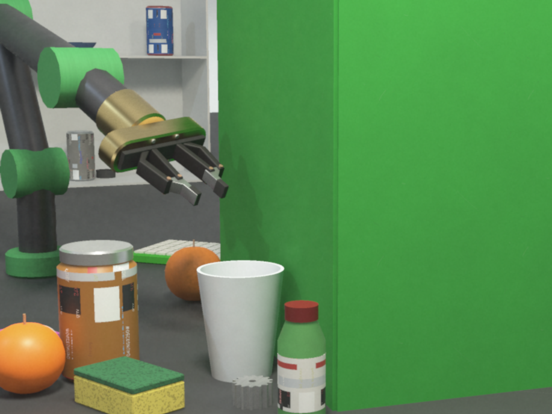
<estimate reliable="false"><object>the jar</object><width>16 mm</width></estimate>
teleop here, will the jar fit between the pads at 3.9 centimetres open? No.
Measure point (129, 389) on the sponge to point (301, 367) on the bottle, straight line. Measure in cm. 15.5 centimetres.
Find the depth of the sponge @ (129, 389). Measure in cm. 95.3 centimetres.
